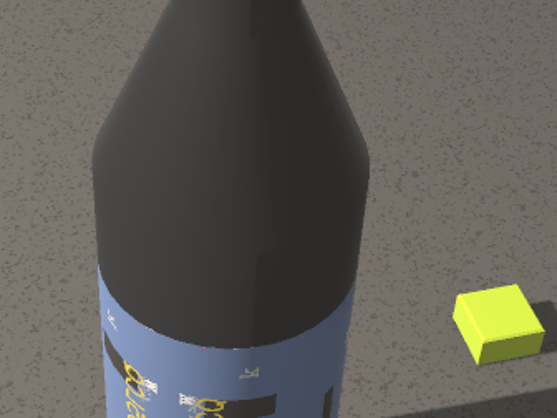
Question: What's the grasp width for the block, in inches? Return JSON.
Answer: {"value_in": 1.2}

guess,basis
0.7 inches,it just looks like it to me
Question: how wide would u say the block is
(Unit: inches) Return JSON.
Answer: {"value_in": 1.2}

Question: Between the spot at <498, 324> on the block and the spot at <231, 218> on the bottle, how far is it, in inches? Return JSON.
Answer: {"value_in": 9.8}

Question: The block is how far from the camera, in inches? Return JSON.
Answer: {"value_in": 21.2}

